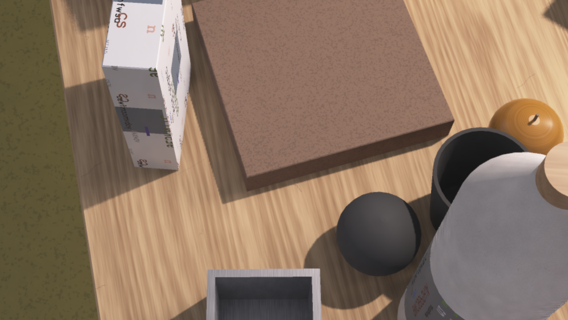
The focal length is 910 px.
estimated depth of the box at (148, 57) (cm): 62
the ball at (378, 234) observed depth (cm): 69
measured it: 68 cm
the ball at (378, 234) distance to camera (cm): 68
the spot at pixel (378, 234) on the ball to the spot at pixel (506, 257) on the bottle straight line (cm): 20
